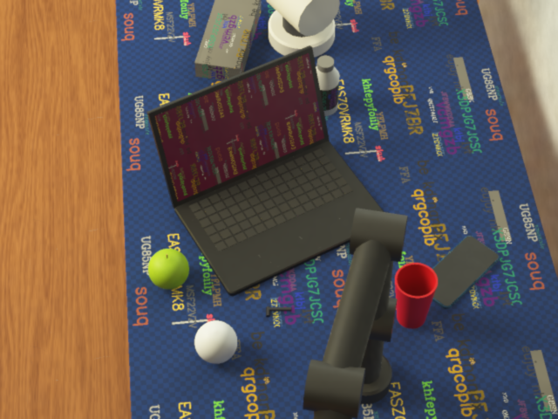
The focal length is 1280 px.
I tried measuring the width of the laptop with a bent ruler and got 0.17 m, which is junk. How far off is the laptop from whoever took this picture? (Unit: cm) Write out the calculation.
Physical size ~ 31.0 cm
Edges: (174, 210), (330, 142)
Size in the image = sqrt((330 - 174)**2 + (210 - 142)**2) = 170 px
Depth = focal length * physical size / size in the image = 1280 * 31.0 / 170 = 233.4 cm
